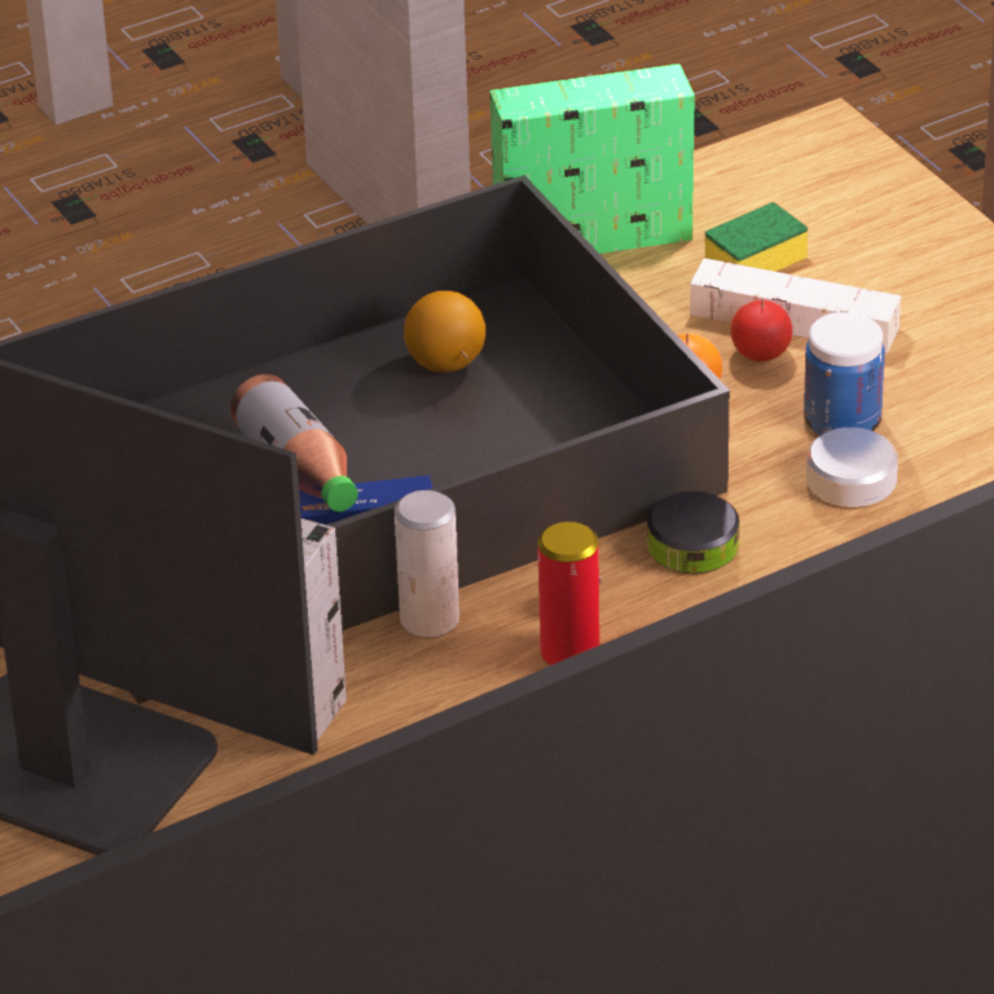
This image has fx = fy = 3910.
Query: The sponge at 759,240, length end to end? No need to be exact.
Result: 10cm
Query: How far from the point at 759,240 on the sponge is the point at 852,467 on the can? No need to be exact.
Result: 37cm
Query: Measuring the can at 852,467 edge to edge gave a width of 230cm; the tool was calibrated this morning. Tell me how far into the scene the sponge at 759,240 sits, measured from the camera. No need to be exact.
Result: 391cm
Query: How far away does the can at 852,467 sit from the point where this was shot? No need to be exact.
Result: 363cm
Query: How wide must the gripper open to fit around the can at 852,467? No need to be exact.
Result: About 8cm, going by the photo. Is 230cm a typo?
